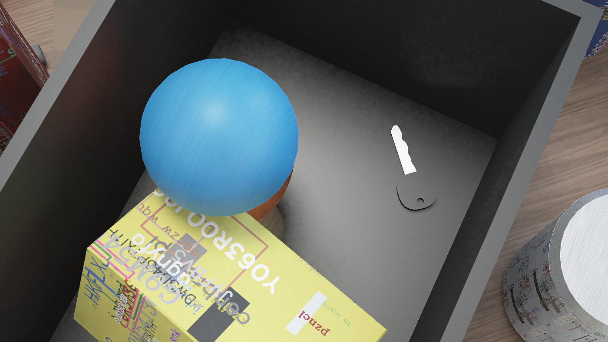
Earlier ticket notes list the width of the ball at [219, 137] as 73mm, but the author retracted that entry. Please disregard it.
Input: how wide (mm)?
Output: My estimate is 66mm.
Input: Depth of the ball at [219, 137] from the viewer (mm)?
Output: 357mm or so.
